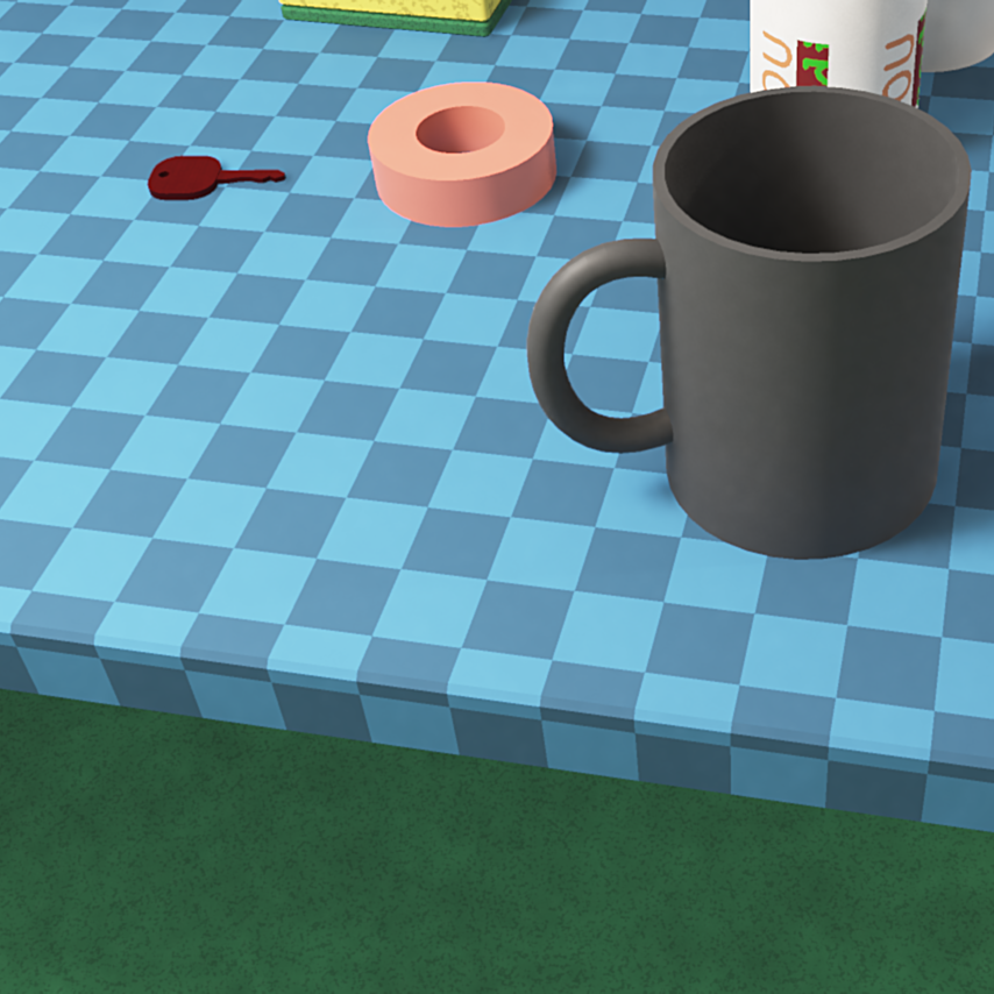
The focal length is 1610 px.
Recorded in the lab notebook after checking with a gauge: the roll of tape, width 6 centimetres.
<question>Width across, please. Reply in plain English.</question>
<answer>6 centimetres wide.</answer>
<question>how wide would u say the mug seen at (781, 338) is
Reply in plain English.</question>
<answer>10 centimetres wide.</answer>
